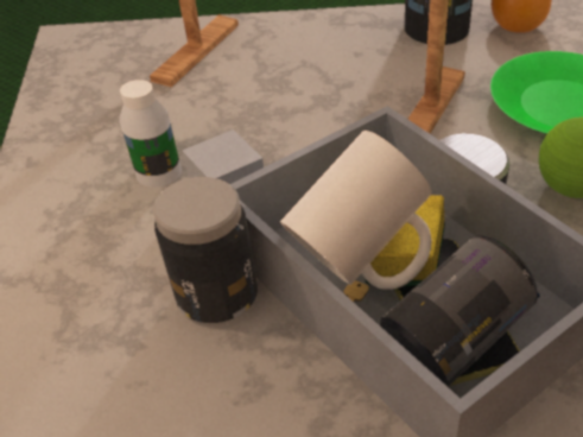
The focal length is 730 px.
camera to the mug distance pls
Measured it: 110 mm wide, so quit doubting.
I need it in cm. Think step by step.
Physical size = 11.0 cm (given)
Edges: (325, 174), (423, 264)
Apparent size = √((423 - 325)² + (264 - 174)²) = 133 px
Distance = focal length · physical size / apparent size = 730 · 11.0 / 133 = 60.4 cm
